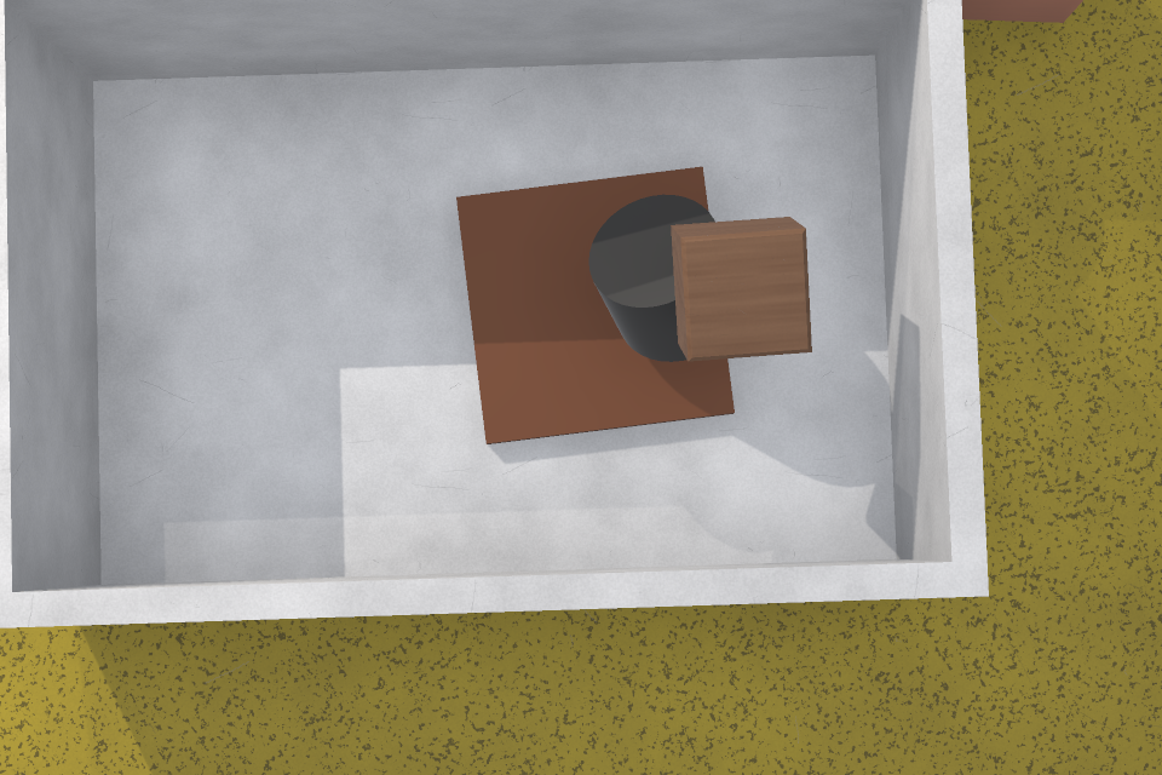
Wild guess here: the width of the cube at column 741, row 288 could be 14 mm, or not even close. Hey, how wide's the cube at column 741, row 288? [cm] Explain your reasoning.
Distance from the camera ~ 66.8 cm
Endpoints: (675, 293), (807, 284)
Size in the image = sqrt((807 - 675)**2 + (293 - 284)**2) = 132 px
Focal length ~ 2160 px
Actual size = distance from the camera * size in the image / focal length = 66.8 * 132 / 2160 = 4.1 cm
